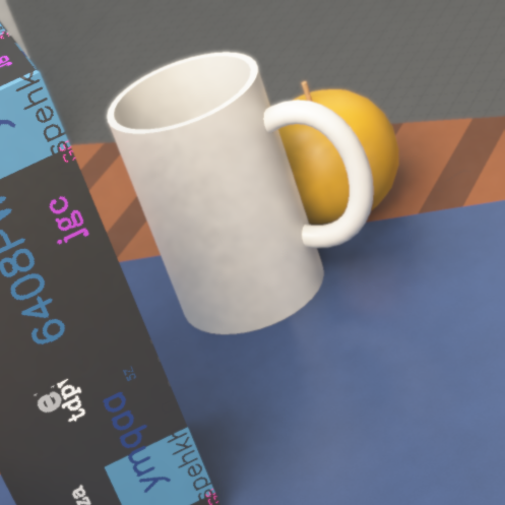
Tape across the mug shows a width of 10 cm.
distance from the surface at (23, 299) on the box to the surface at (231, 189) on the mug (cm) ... 16
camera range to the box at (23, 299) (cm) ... 47
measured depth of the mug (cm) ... 59
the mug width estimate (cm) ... 10
